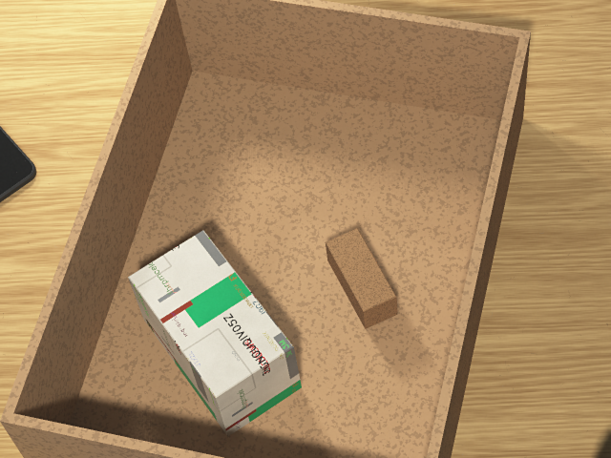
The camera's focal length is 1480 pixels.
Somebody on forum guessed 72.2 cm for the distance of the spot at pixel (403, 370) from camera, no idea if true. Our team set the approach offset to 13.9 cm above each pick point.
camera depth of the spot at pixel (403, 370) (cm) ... 114.9
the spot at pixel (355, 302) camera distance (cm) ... 116
